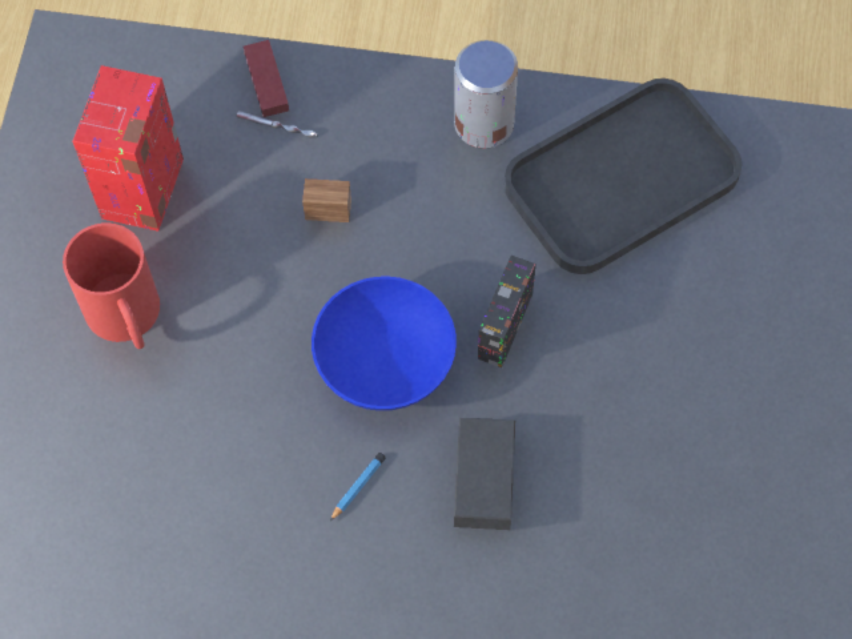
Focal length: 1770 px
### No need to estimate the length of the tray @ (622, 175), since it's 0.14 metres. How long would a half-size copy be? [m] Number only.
0.07

